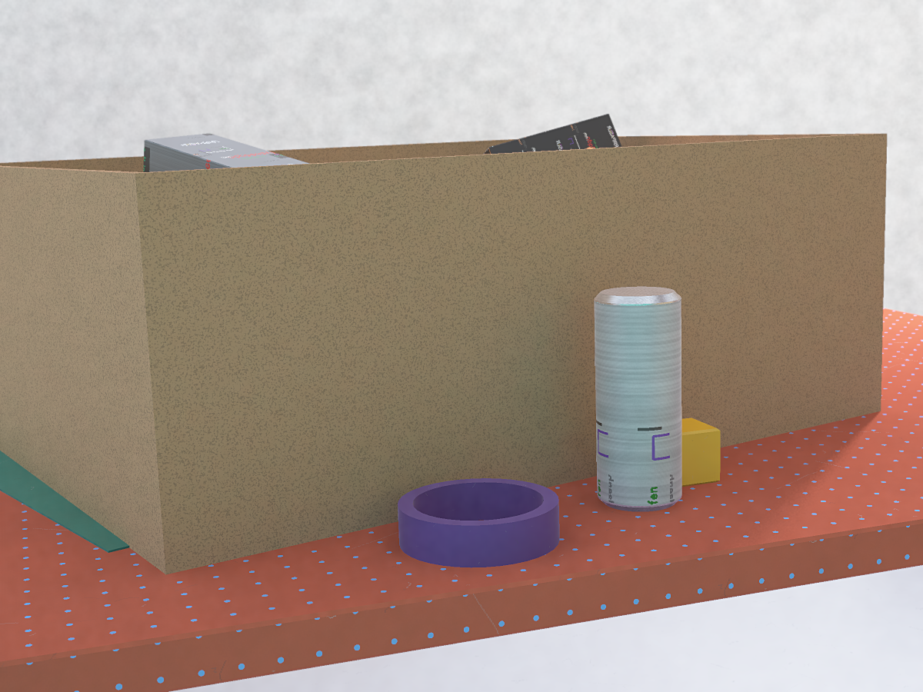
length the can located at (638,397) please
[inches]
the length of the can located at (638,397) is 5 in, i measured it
5 in.
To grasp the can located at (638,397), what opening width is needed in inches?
About 1.9 in.
